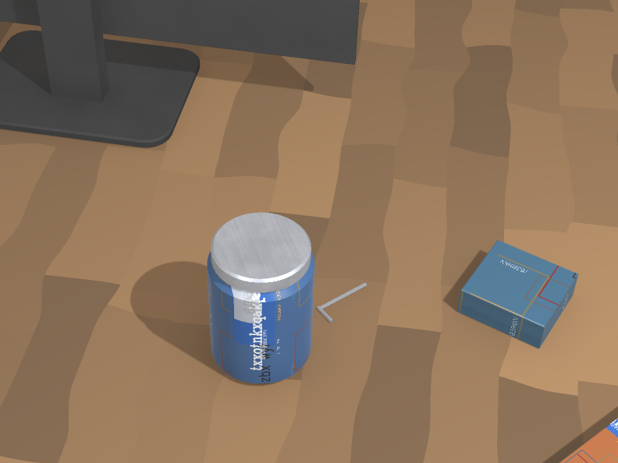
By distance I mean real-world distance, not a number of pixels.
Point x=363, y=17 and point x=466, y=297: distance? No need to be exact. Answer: approx. 48cm
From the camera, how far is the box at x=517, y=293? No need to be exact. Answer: approx. 99cm
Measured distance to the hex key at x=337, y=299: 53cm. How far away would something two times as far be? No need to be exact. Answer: 106cm
